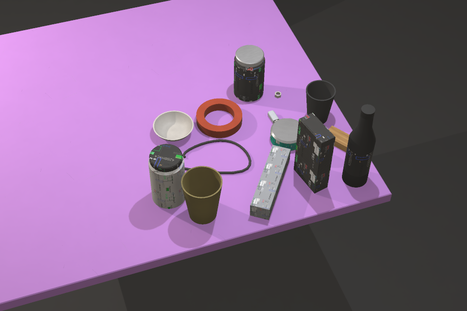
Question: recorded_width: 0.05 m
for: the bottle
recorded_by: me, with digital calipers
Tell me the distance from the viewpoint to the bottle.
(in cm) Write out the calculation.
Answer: True span = 5.0 cm (as stated)
Edge pixels: (348, 143), (373, 148)
Span in pixels = √((373 - 348)² + (148 - 143)²) = 25 px
Focal length ≈ 770 px
Distance = focal length × true span / span in pixels = 770 × 5.0 / 25 = 154.0 cm
